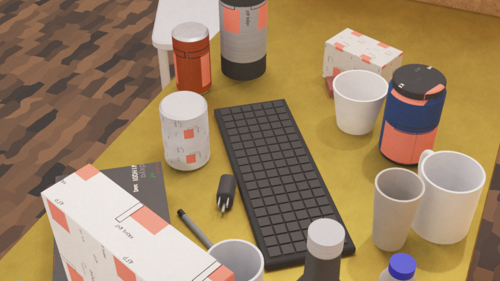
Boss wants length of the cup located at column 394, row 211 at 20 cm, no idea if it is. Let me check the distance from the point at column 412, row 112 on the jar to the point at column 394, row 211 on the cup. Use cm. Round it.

19 cm

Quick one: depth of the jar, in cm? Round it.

94 cm

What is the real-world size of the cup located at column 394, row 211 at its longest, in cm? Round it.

12 cm

